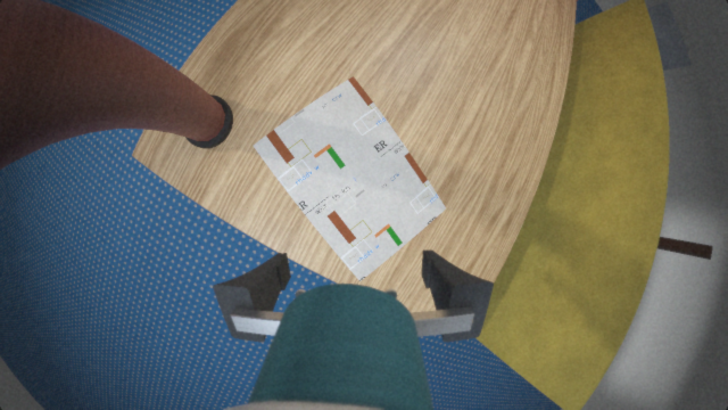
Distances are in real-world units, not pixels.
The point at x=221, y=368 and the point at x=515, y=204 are 169 centimeters apart.
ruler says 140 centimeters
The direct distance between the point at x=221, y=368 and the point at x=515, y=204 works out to 140 centimeters.
